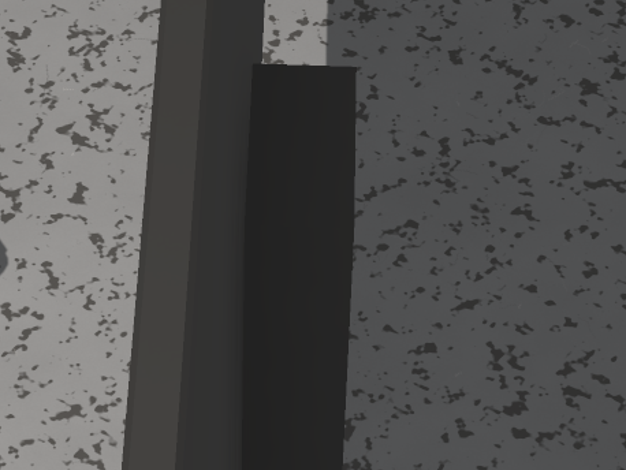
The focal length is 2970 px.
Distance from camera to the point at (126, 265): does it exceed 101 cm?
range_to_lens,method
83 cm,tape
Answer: no
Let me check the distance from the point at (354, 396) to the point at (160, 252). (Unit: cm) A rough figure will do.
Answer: about 47 cm
